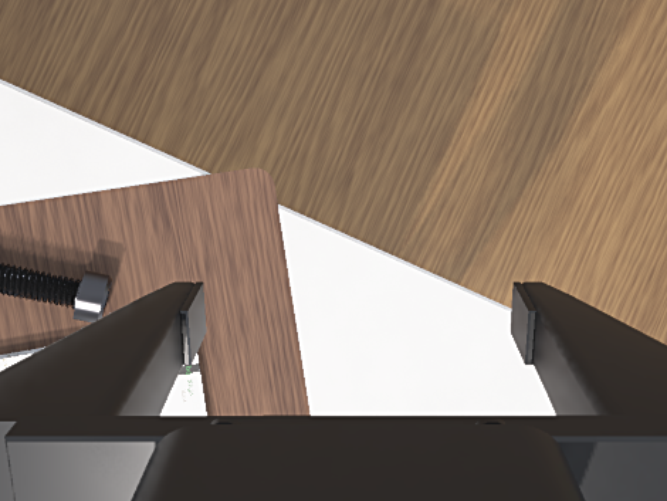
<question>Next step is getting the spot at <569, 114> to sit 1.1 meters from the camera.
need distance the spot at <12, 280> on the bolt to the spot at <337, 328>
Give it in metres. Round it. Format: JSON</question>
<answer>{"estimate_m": 0.17}</answer>
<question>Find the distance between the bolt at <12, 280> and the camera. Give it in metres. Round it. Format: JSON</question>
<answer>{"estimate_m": 0.37}</answer>
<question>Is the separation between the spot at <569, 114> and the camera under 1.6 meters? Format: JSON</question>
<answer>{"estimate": true}</answer>
